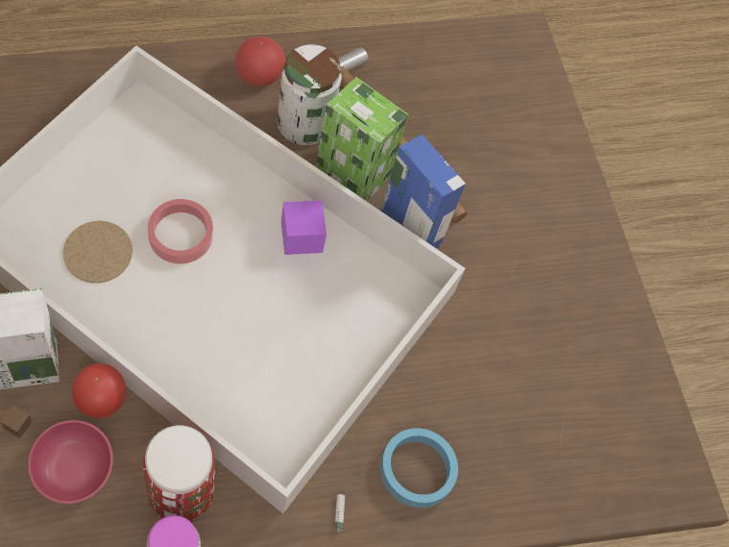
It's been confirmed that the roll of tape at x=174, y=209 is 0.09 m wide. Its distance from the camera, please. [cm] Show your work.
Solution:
True span = 9.0 cm (as stated)
Edges: (148, 231), (212, 231)
Apparent span = 212 - 148 = 64 px
Focal length ~ 1060 px
Depth = focal length * true span / apparent span = 1060 * 9.0 / 64 = 149.1 cm
